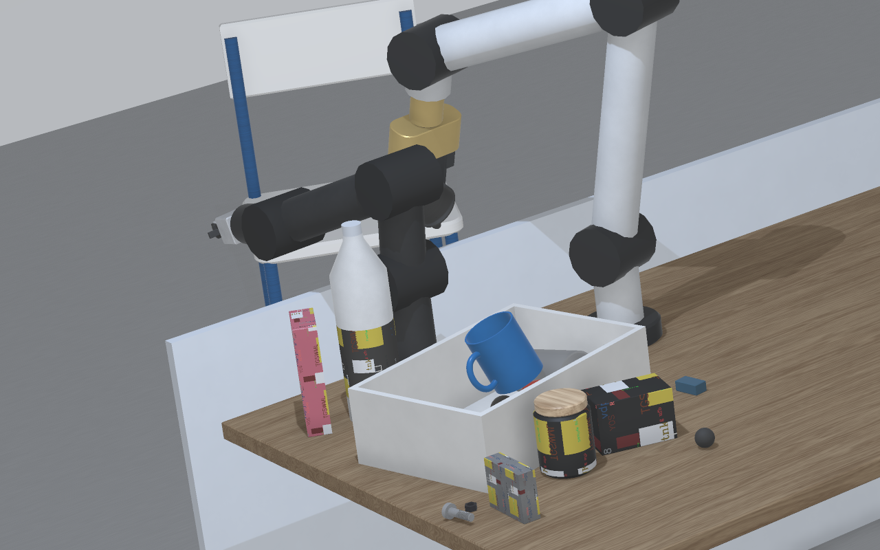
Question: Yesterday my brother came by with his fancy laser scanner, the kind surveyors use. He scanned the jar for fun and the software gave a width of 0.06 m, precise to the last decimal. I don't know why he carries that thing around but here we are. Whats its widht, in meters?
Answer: 0.06 m

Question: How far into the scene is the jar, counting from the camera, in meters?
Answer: 3.14 m

